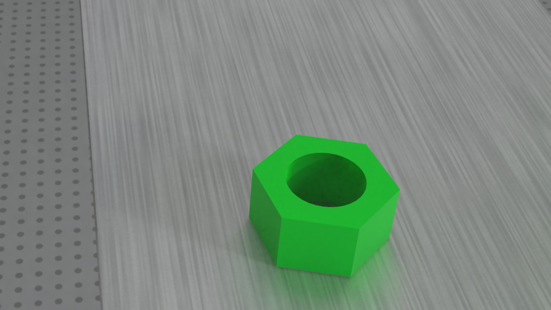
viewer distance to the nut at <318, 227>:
0.262 m
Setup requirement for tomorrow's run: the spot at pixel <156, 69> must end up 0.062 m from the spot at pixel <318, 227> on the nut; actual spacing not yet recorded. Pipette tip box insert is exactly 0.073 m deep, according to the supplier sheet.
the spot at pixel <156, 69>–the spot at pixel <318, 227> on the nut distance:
0.115 m
